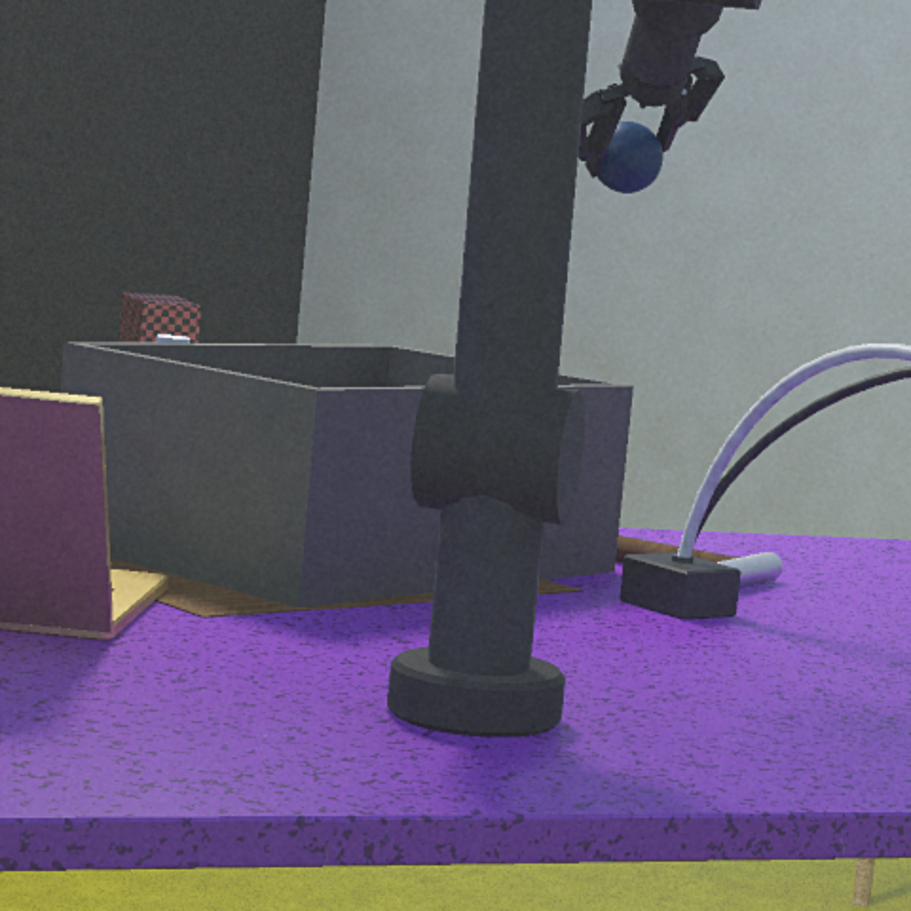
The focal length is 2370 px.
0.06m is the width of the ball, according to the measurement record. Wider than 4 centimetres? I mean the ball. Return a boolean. true
